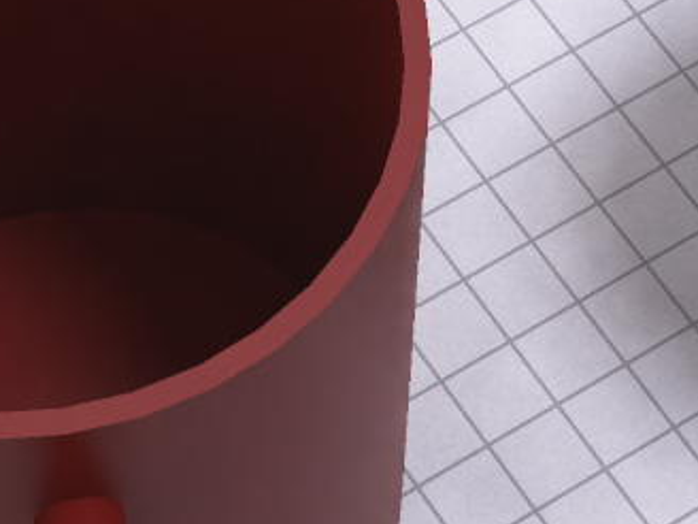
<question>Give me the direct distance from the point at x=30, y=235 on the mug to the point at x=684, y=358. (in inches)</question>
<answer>3.8 inches</answer>
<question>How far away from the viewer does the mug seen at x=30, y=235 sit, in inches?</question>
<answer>17.1 inches</answer>
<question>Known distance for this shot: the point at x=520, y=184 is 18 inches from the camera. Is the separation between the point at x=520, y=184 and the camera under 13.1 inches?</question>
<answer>no</answer>
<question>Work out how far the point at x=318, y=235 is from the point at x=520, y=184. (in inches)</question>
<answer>1.8 inches</answer>
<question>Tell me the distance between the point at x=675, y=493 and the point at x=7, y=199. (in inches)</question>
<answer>4.3 inches</answer>
